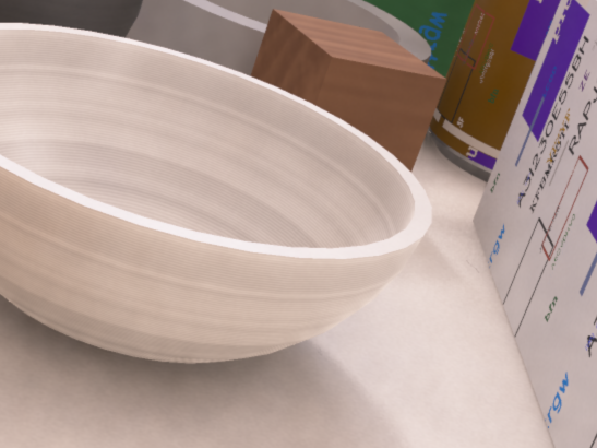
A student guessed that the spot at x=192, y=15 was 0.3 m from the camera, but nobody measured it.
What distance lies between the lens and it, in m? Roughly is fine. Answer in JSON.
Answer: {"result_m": 0.32}
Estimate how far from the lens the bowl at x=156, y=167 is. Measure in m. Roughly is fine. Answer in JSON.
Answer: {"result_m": 0.24}
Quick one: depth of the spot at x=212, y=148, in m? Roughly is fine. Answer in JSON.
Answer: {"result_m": 0.25}
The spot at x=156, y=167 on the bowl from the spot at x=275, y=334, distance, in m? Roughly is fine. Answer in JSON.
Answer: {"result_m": 0.07}
